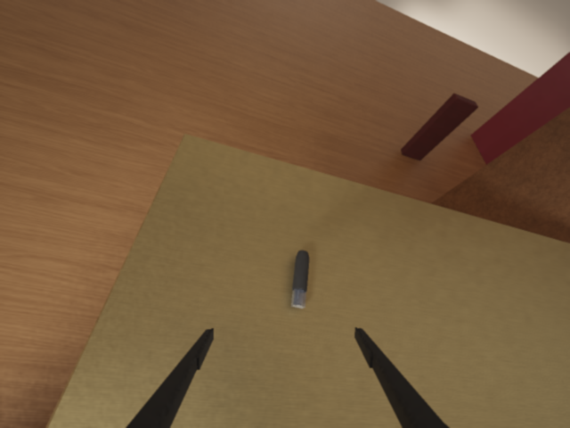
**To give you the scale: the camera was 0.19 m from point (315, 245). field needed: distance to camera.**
0.19 m

